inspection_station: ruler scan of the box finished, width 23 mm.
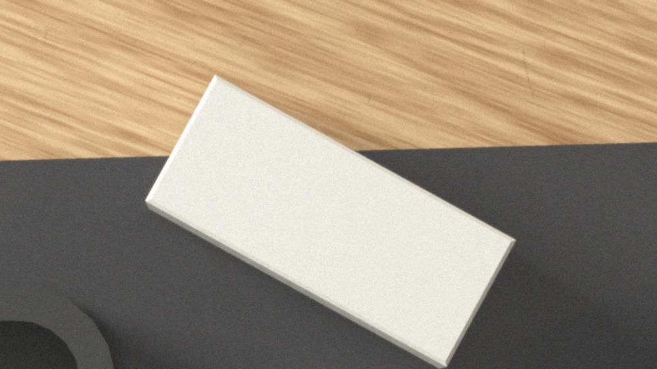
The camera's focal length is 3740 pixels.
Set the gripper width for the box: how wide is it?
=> 23 mm.
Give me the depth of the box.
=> Around 577 mm.
